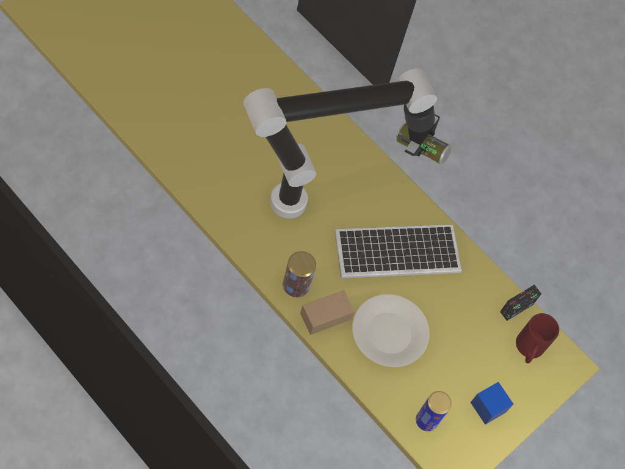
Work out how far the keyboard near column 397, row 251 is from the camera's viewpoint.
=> 2.68 metres.
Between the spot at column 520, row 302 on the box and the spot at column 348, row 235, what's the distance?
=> 0.44 metres.
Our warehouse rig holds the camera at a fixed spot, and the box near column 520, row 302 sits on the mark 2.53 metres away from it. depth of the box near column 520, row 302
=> 2.53 metres.
